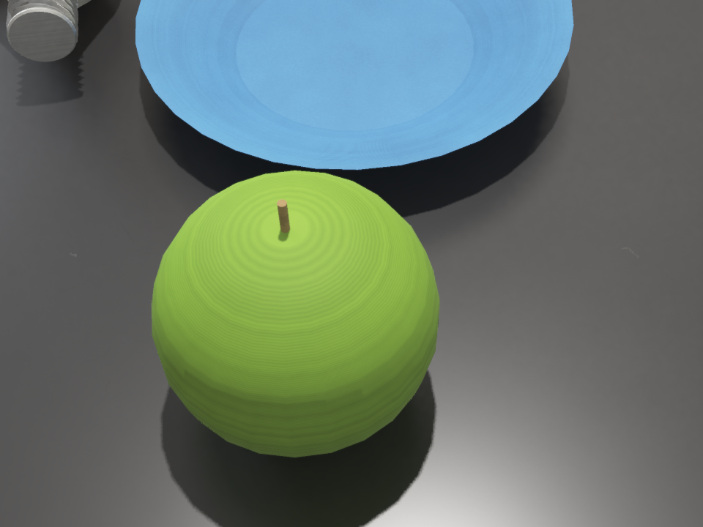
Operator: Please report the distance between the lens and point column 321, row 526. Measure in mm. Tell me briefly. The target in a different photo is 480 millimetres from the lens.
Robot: Roughly 306 millimetres from the viewpoint.
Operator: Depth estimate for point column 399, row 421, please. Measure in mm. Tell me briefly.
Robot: Estimated at 325 millimetres.
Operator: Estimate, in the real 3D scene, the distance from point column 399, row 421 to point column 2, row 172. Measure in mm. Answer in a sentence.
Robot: It's about 178 millimetres.
